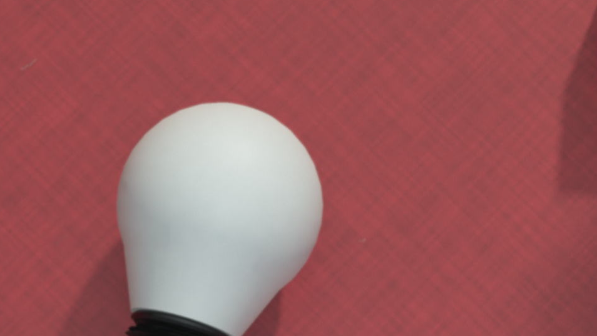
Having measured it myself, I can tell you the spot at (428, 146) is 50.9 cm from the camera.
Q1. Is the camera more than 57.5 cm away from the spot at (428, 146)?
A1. No.

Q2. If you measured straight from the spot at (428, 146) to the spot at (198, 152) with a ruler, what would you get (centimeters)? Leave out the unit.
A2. 5.6

